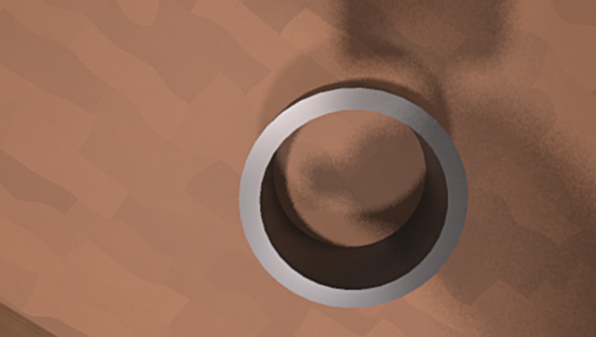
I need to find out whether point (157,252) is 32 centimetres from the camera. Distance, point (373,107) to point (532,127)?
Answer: about 10 centimetres
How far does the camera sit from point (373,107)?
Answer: about 18 centimetres
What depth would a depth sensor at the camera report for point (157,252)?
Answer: about 26 centimetres
